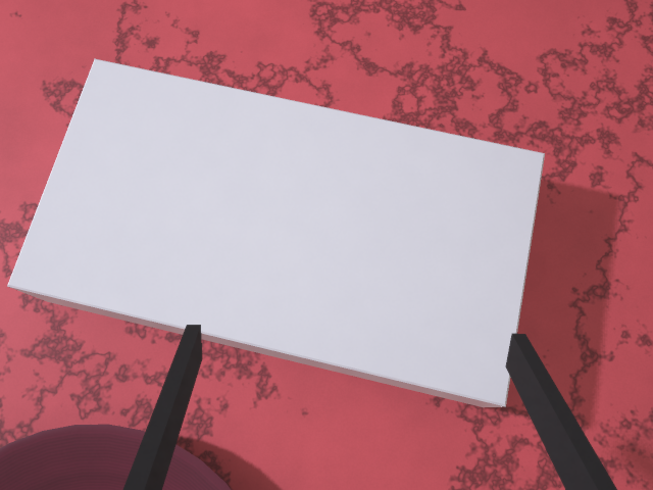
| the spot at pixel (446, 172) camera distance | 0.27 meters |
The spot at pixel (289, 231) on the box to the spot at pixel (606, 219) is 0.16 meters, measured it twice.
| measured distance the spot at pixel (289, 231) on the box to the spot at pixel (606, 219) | 0.16 meters |
